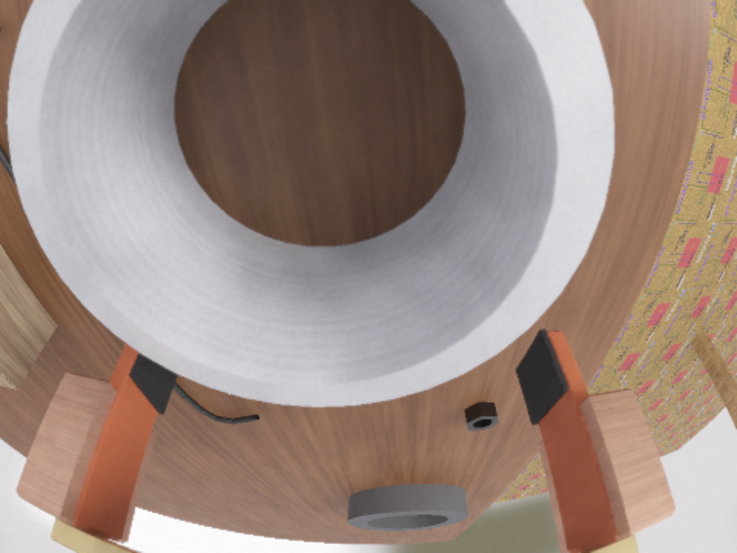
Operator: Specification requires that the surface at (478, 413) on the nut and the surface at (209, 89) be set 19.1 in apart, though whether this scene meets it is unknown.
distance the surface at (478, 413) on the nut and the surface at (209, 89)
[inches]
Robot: 6.7 in
